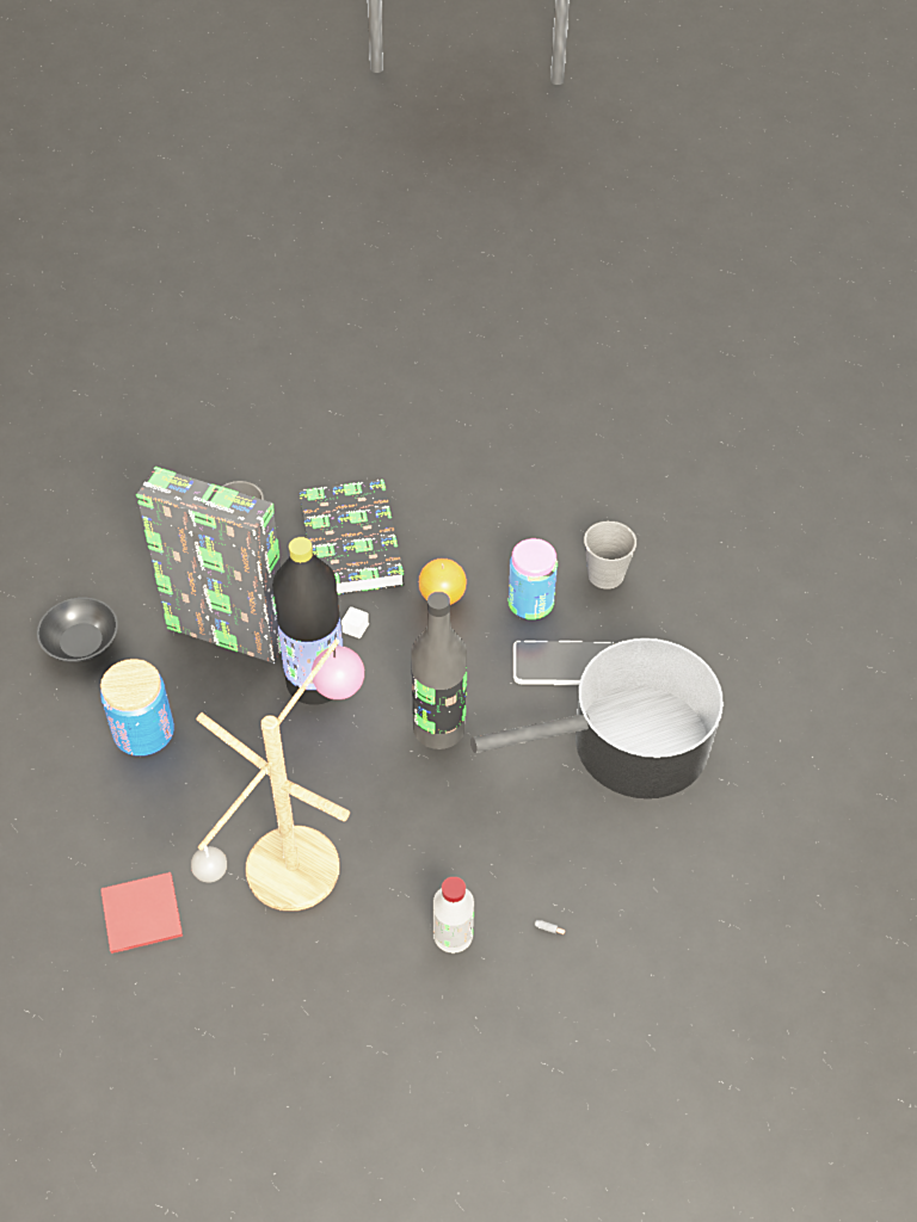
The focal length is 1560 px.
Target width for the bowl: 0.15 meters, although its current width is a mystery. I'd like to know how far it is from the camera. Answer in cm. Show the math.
True size ~ 11.6 cm
Endpoints: (37, 630), (116, 630)
Size in the image = 116 - 37 = 79 px
Depth = focal length * true size / size in the image = 1560 * 11.6 / 79 = 229.1 cm
